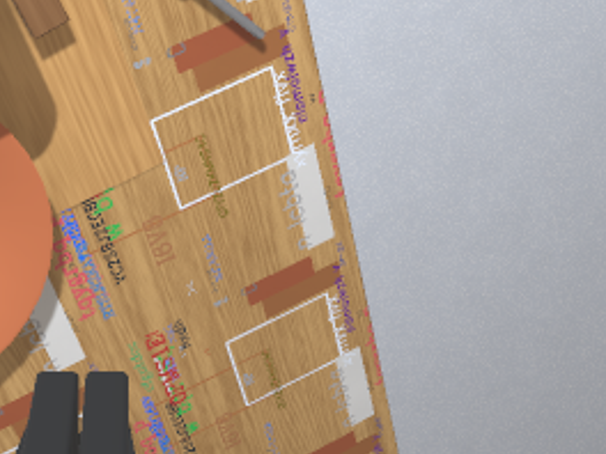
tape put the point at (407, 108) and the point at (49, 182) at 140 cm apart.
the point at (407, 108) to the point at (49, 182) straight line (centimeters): 140
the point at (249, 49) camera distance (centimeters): 72
